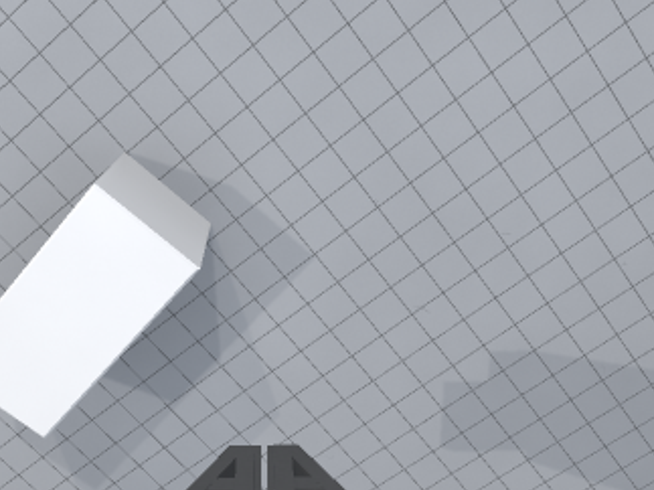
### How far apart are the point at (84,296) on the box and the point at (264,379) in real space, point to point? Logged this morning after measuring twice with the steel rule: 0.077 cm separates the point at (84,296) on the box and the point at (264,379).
Roughly 0.077 metres. The 0.077 cm figure must have the wrong number or unit.

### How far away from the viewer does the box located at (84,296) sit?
0.169 metres.

